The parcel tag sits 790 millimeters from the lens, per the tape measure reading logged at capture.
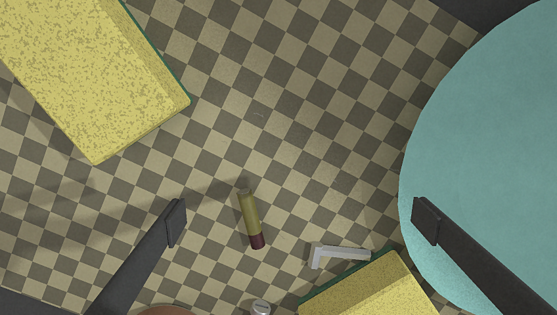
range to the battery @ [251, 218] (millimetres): 210
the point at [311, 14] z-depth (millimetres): 185
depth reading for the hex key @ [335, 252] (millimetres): 223
